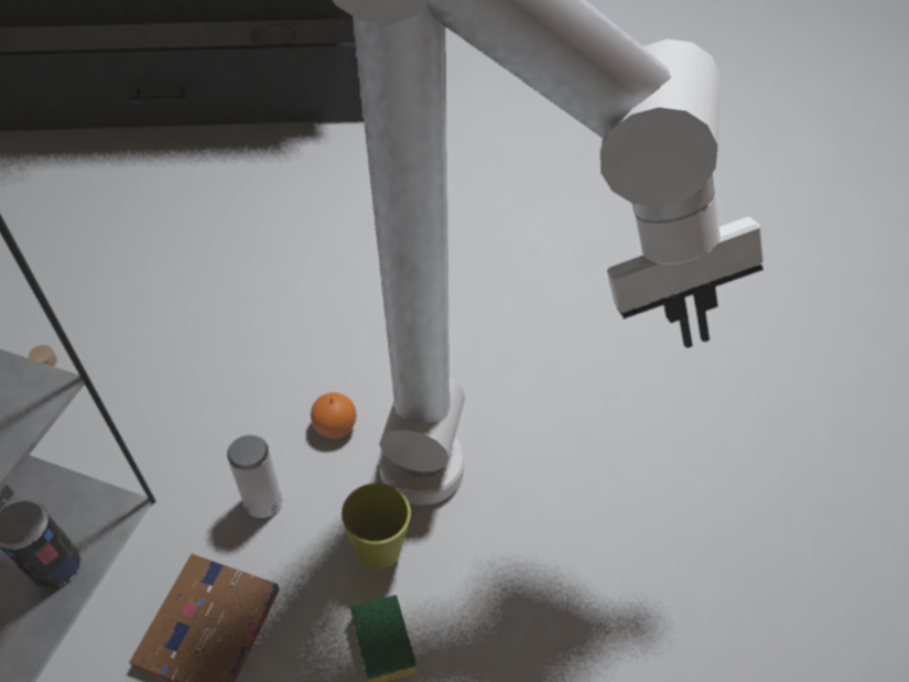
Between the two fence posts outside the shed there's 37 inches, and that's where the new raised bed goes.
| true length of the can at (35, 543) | 5 inches |
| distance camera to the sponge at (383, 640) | 36.7 inches |
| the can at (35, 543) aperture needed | 2.5 inches |
